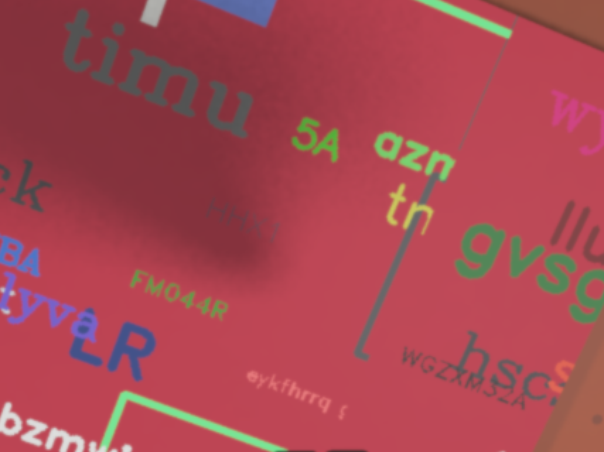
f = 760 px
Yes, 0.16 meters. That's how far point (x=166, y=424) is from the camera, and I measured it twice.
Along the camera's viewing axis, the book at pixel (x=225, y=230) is 0.15 meters out.
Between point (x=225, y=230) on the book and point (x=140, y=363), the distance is 0.033 meters.
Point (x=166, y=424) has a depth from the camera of 0.16 meters.
